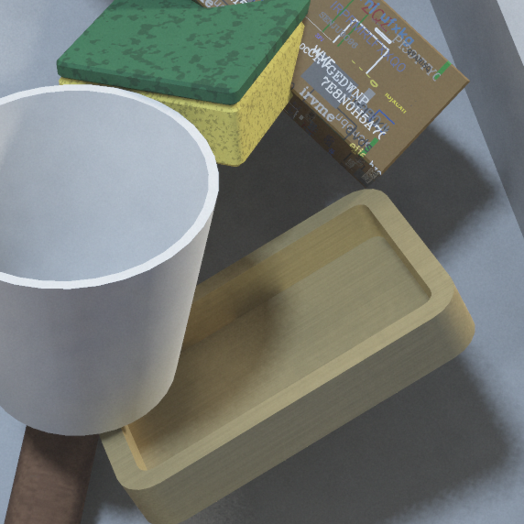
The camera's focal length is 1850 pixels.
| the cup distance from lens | 24 inches |
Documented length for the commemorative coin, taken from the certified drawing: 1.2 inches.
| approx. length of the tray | 4.7 inches |
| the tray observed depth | 23.6 inches |
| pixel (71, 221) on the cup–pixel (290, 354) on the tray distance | 3.3 inches |
